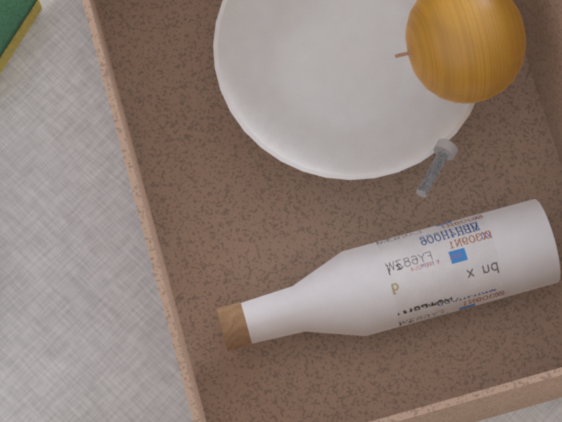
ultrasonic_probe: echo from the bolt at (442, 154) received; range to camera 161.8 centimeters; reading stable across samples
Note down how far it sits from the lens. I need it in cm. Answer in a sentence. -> Measured from the camera, the bolt at (442, 154) is 161.8 centimeters away.
